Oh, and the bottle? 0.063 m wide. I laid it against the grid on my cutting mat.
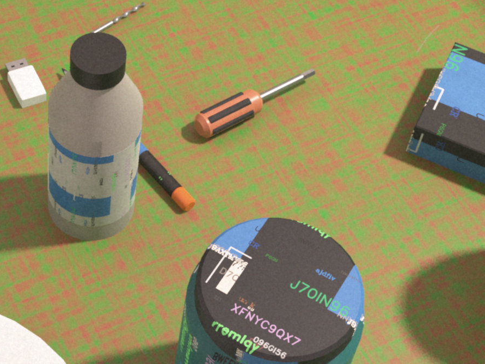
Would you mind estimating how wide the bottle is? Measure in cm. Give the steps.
True size = 6.3 cm (your figure)
Answer: 6.3 cm
